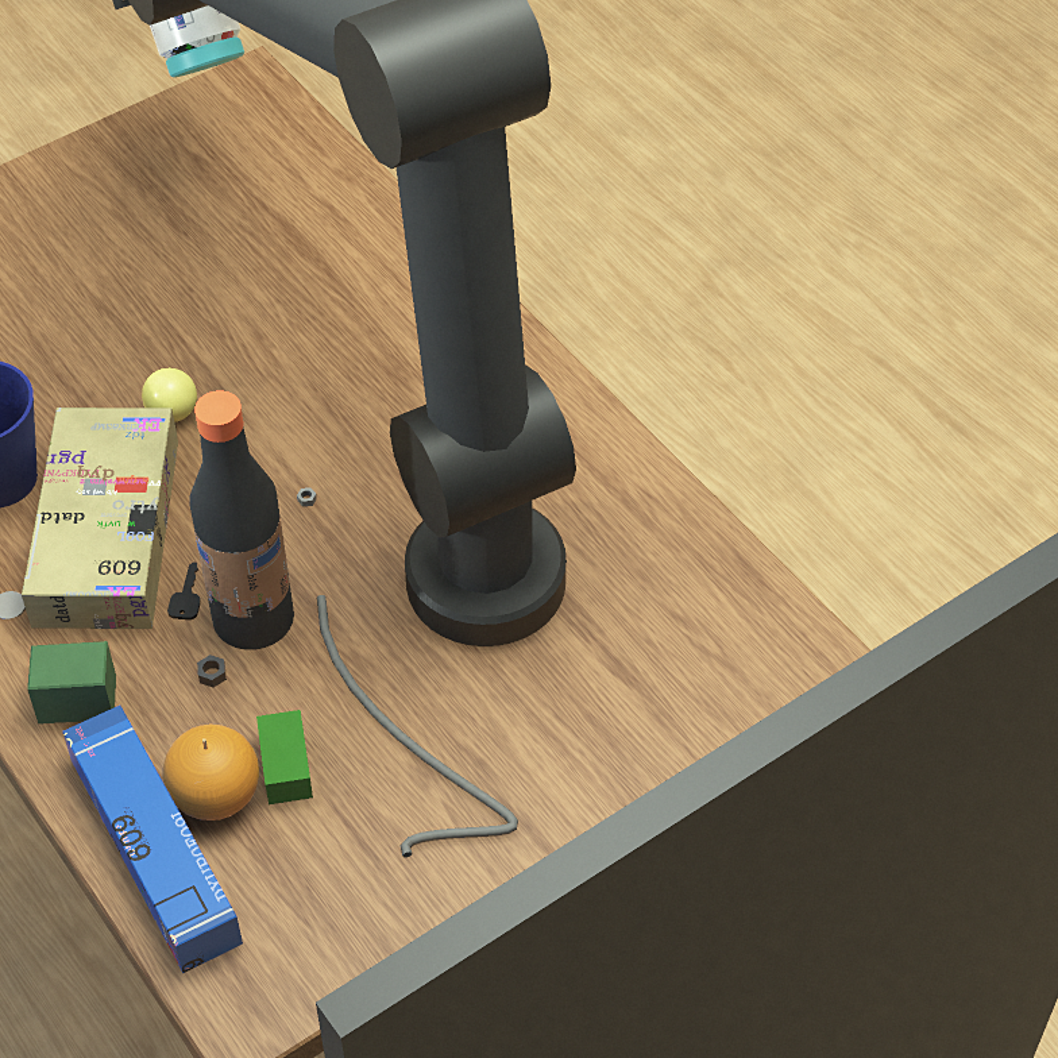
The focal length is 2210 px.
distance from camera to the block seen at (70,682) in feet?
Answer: 5
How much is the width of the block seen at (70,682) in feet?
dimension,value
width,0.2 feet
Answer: 0.2
